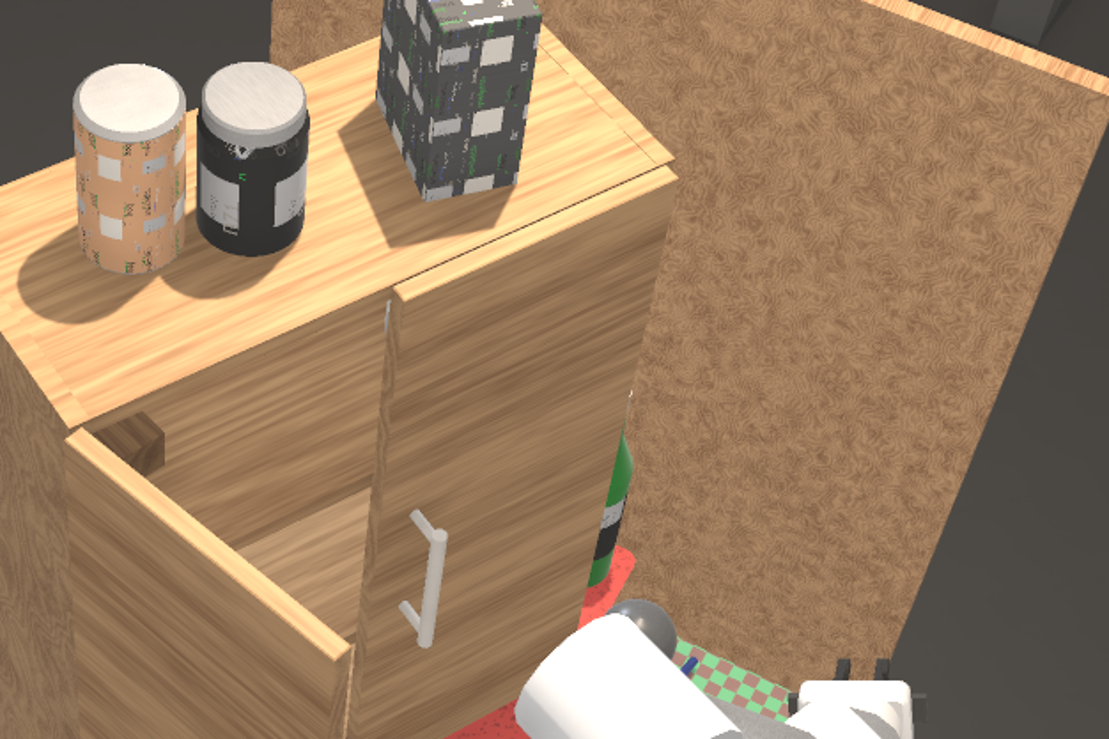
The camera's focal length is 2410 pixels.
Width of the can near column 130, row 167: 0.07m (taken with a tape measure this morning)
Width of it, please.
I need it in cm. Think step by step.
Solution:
Real size ≈ 7.0 cm (your figure)
Answer: 7.0 cm
